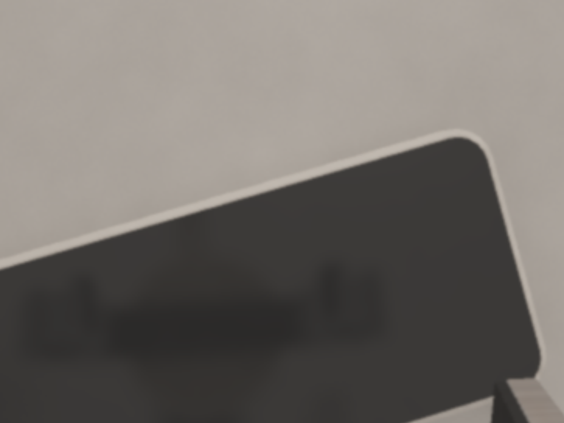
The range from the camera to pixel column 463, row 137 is 0.227 m.
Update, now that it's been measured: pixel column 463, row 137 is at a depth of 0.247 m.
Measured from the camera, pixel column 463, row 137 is 0.247 m away.
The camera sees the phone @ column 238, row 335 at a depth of 0.243 m.
